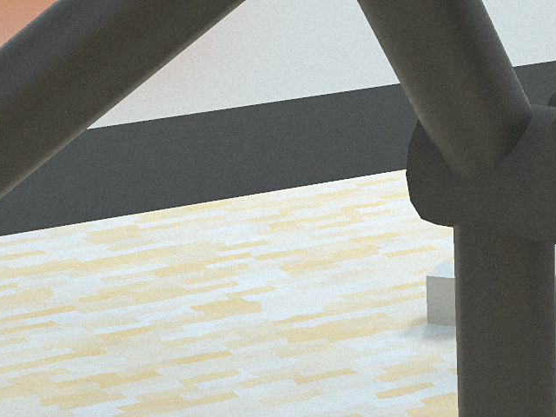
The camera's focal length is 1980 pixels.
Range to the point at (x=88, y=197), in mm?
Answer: 5081
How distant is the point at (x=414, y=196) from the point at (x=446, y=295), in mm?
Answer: 333
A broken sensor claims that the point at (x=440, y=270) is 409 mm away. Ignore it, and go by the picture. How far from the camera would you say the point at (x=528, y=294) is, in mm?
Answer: 929
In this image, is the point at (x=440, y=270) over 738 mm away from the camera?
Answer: yes
